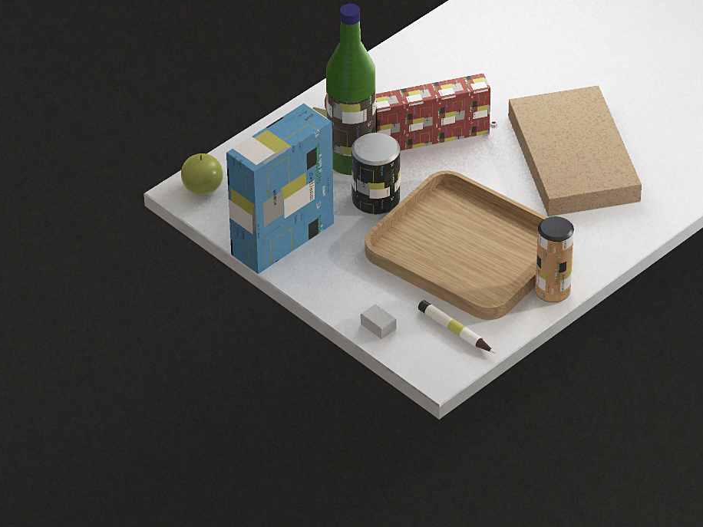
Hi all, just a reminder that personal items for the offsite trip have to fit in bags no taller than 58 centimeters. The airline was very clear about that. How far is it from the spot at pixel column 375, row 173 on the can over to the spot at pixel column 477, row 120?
Approx. 25 centimeters.
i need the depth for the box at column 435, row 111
Approx. 487 centimeters.
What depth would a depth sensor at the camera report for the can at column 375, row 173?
Approx. 474 centimeters.
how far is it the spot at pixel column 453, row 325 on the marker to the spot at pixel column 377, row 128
Approx. 41 centimeters.
